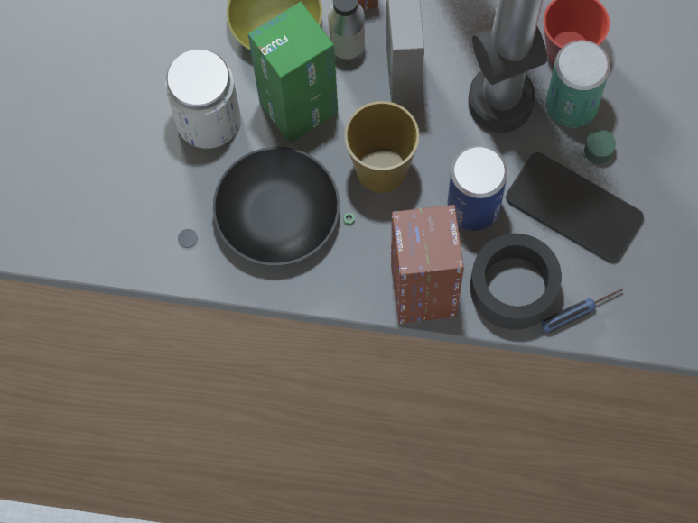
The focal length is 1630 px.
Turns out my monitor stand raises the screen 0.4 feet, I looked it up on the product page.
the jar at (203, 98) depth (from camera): 6.3 feet.
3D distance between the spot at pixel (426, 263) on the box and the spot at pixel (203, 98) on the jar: 1.1 feet.
